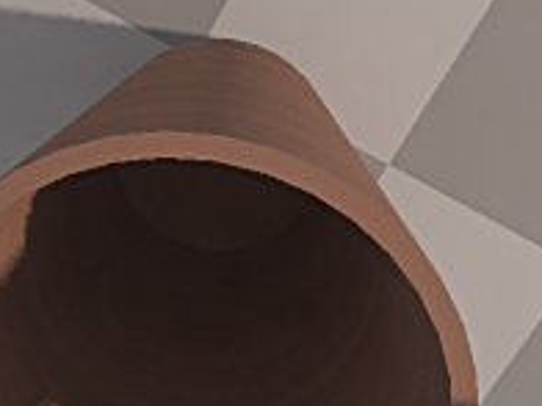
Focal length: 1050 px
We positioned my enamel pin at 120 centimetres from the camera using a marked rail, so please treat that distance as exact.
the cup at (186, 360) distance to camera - 19 centimetres
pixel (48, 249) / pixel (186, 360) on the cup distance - 3 centimetres
